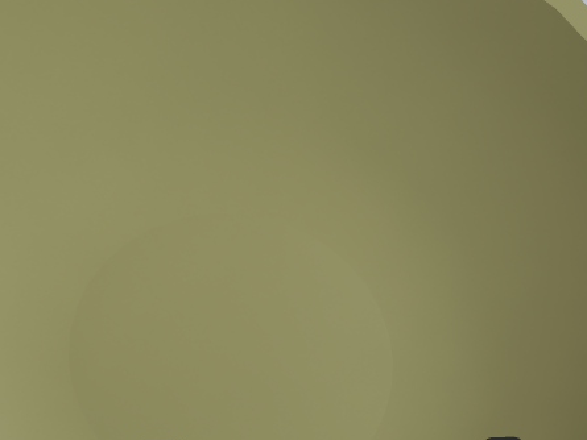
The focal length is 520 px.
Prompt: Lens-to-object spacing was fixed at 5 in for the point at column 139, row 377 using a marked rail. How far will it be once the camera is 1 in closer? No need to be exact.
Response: 4 in

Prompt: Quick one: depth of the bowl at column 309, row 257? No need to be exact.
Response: 5 in

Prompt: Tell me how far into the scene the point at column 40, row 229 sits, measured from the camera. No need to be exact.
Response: 5 in

